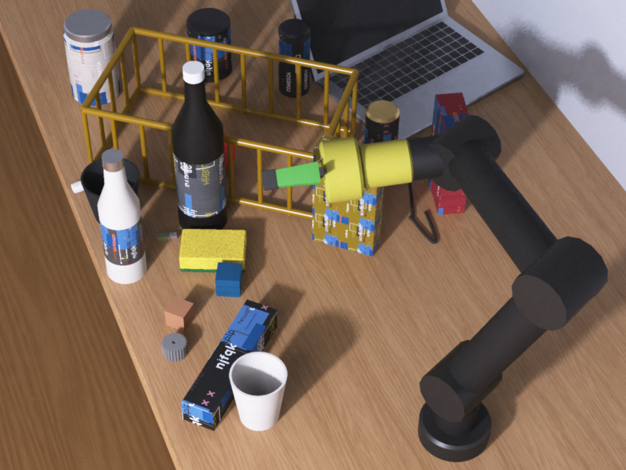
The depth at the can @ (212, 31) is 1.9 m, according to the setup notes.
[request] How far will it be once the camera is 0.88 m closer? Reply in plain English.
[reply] That comes to 1.02 m.
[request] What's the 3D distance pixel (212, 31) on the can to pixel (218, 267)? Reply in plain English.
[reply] The vector from pixel (212, 31) on the can to pixel (218, 267) has a length of 0.4 m.
